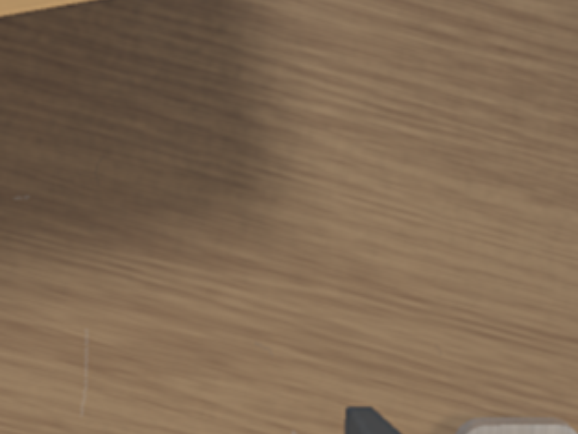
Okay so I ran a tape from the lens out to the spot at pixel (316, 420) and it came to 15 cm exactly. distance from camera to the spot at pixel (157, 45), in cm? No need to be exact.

13 cm

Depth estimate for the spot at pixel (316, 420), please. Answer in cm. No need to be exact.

15 cm

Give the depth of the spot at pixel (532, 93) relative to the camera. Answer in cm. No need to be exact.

14 cm

